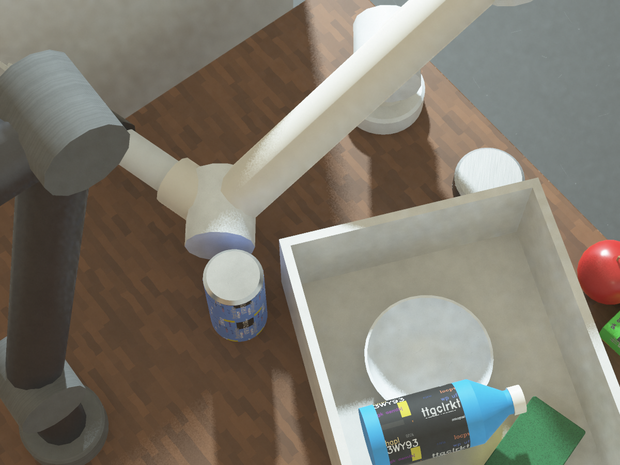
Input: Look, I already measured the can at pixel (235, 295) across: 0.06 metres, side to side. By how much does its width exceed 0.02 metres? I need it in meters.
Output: 0.04 metres
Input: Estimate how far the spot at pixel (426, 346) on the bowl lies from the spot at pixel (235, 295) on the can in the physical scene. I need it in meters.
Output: 0.23 metres
